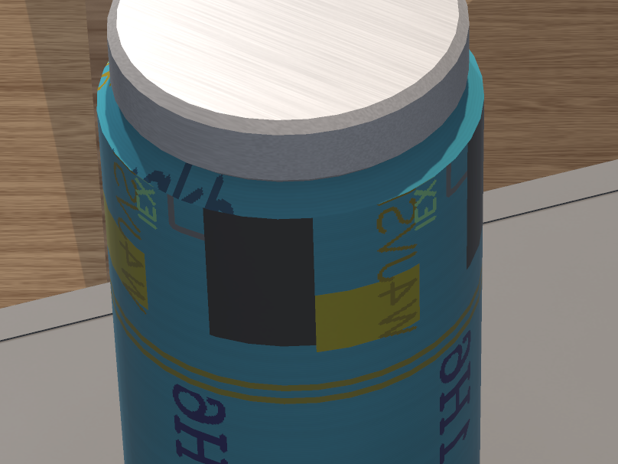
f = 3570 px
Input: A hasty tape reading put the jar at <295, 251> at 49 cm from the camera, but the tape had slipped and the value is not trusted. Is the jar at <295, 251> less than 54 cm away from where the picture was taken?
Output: No.
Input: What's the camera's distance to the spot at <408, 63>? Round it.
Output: 68 cm.
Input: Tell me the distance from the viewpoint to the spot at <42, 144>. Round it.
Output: 299 cm.
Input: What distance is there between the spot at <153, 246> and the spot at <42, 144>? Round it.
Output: 230 cm.
